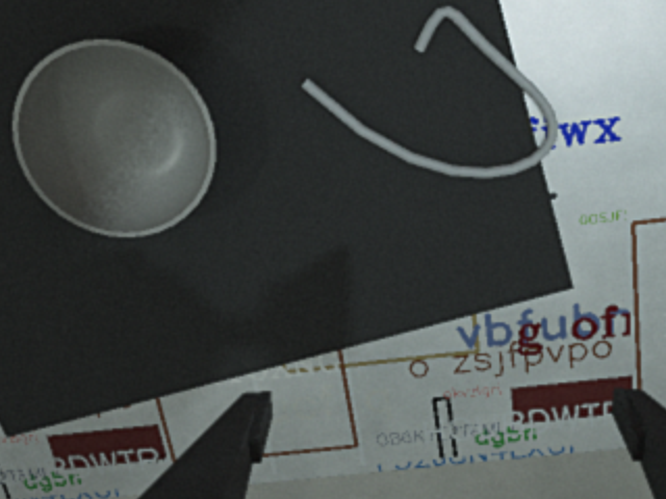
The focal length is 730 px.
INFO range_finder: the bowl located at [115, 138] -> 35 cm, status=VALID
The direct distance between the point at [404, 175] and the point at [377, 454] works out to 16 cm.
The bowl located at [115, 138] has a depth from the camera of 35 cm.
